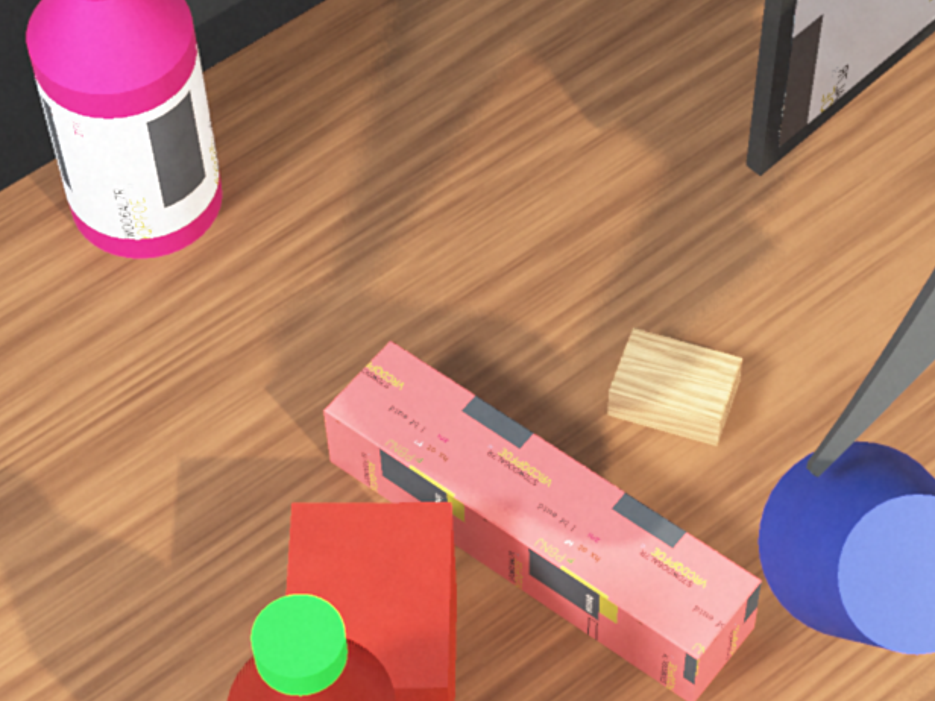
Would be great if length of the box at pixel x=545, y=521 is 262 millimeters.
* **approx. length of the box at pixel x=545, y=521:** 191 millimeters
